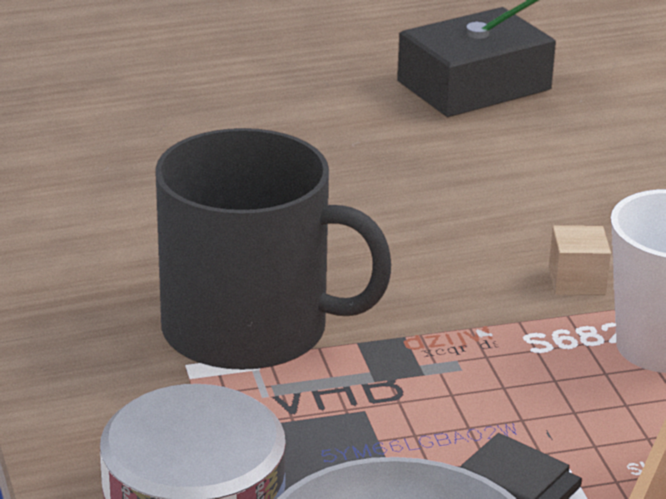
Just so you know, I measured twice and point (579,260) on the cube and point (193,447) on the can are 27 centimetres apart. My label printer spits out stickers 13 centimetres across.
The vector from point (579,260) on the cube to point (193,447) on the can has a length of 27 centimetres.
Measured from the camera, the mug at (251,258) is 87.2 centimetres away.
